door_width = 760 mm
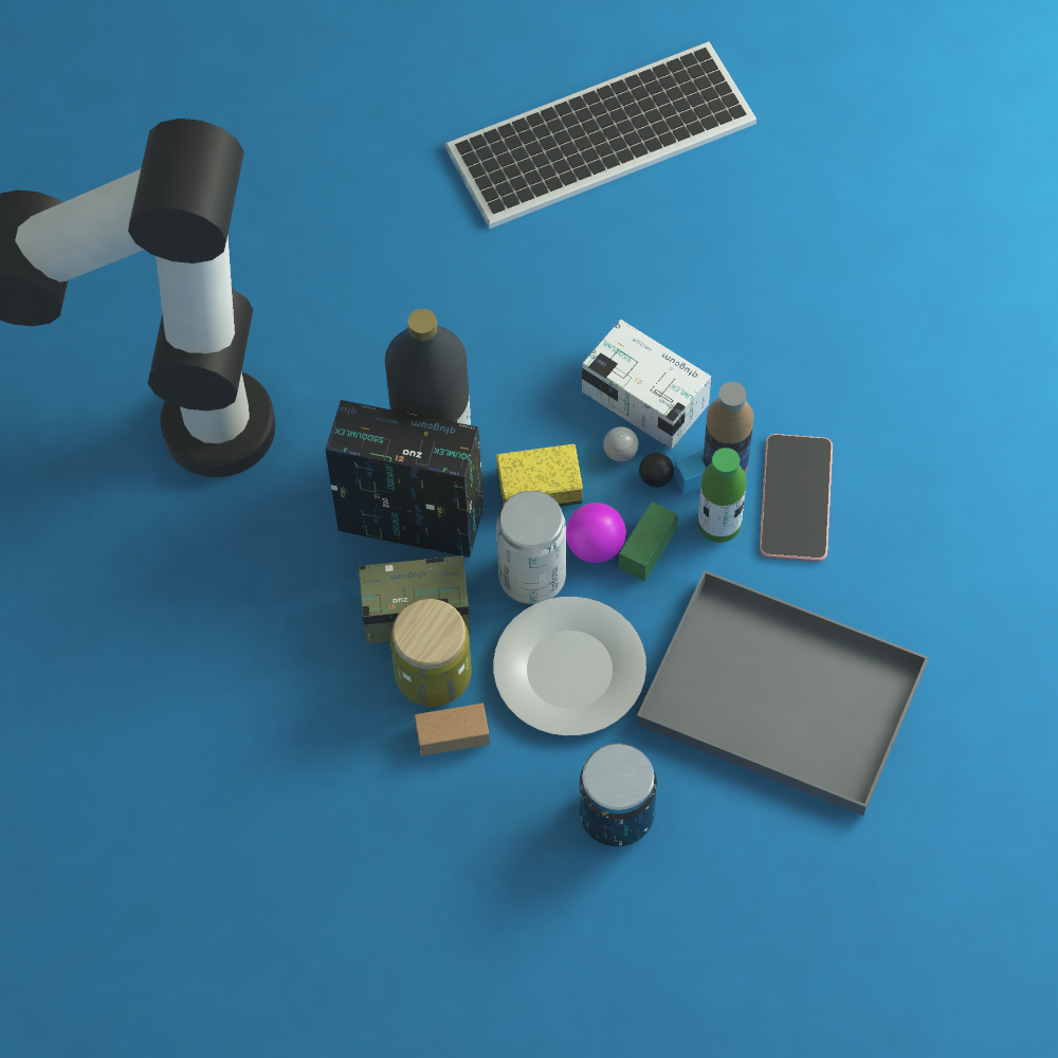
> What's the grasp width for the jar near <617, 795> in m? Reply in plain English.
My estimate is 0.08 m.
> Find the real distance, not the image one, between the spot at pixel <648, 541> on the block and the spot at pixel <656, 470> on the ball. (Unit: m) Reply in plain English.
Estimated: 0.09 m.
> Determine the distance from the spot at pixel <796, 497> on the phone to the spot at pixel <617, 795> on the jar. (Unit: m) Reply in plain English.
Roughly 0.46 m in a straight line.
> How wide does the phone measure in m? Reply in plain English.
I'd put it at 0.08 m.
